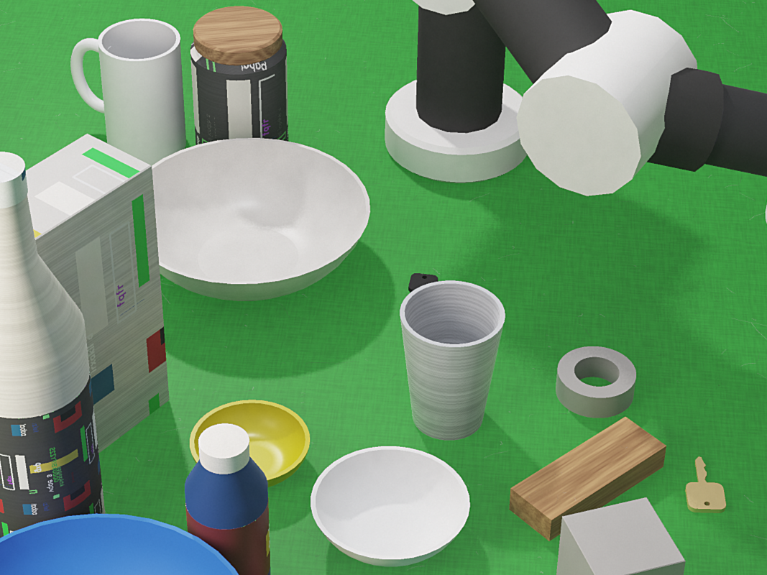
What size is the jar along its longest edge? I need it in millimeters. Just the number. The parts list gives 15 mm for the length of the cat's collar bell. 106
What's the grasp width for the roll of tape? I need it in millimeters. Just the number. 55
